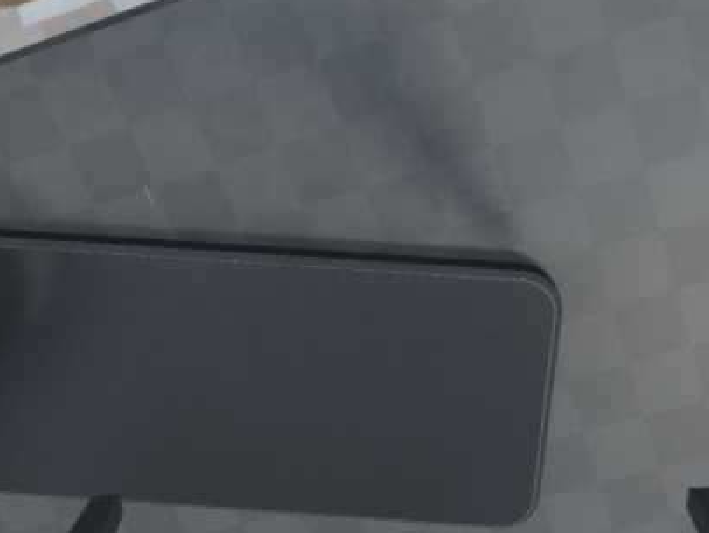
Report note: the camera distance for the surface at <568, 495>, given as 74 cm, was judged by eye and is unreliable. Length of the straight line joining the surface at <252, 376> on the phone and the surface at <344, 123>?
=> 6.5 cm
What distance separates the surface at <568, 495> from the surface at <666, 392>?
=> 3.8 cm
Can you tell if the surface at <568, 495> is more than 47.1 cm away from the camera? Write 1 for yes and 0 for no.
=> 0
